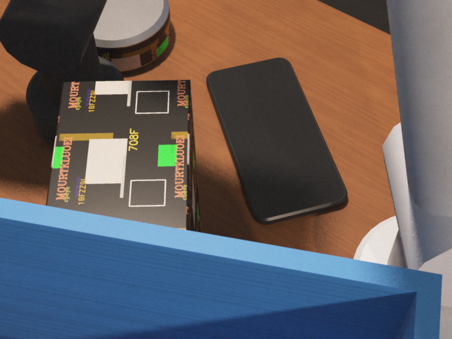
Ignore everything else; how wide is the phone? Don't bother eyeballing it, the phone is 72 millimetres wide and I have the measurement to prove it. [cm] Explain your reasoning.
Physical size ≈ 7.2 cm (as stated)
There's nothing to calculate: the width is 7.2 cm.
